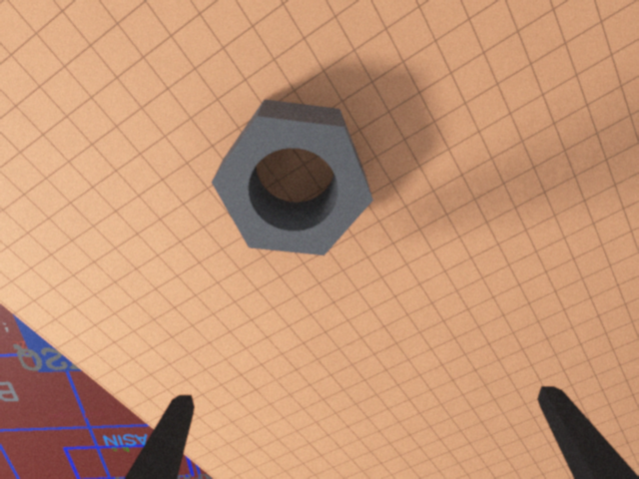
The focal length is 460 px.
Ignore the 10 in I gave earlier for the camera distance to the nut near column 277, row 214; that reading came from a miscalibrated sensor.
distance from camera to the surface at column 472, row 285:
6.6 in.
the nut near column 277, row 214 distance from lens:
5.5 in.
